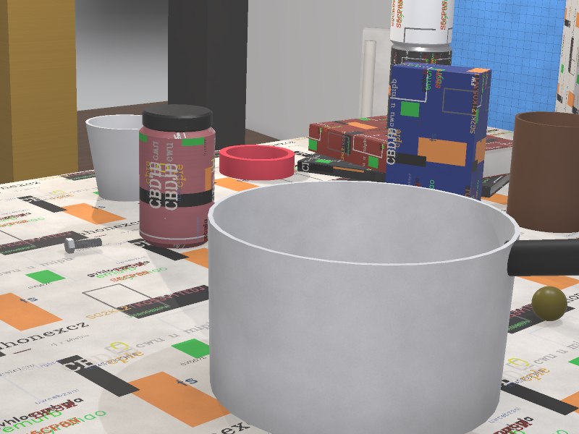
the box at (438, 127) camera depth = 103.9cm
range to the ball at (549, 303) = 83.4cm
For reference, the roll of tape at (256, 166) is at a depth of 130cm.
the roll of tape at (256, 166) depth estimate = 130cm
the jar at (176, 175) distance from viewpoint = 100.2cm
